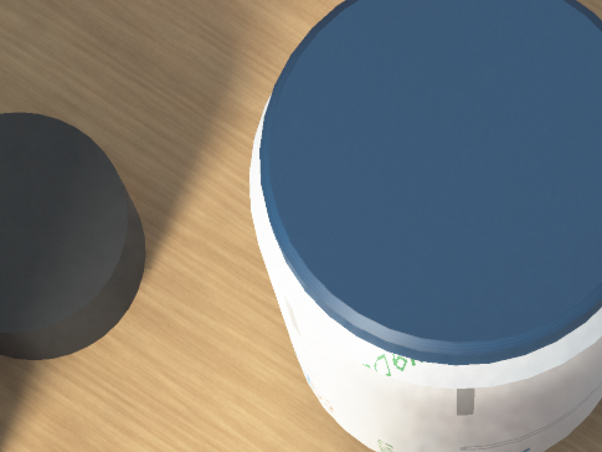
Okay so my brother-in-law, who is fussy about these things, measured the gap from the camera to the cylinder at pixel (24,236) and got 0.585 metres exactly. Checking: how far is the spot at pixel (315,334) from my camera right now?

0.486 metres from the camera.

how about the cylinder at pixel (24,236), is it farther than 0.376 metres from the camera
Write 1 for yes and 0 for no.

1

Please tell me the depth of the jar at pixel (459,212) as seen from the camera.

The camera is 0.466 metres from the jar at pixel (459,212).

